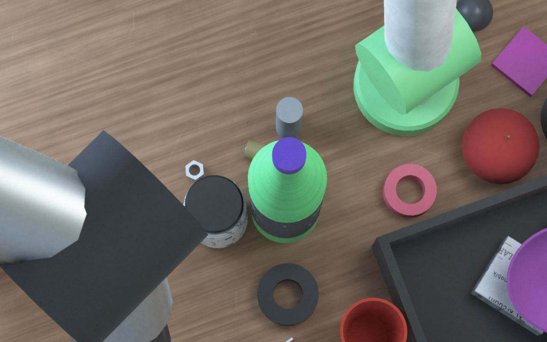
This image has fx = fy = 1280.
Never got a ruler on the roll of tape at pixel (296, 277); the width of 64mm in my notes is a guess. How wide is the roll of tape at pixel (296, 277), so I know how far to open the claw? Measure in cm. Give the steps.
Distance ≈ 136.9 cm
Opposite edges: (257, 294), (318, 294)
Apparent size = 318 − 257 = 61 px
True size = distance × apparent size ÷ focal length = 136.9 × 61 ÷ 1280 = 6.5 cm
